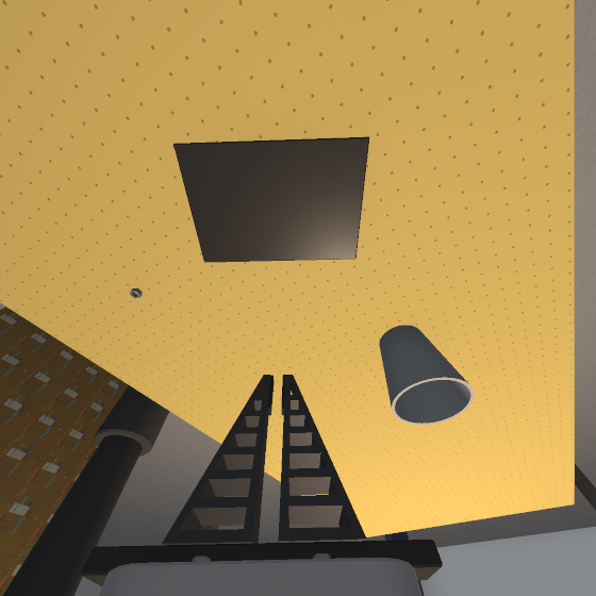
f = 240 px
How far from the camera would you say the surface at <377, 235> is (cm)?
22.5

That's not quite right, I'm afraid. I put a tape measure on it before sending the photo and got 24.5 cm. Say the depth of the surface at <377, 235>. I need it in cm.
24.5

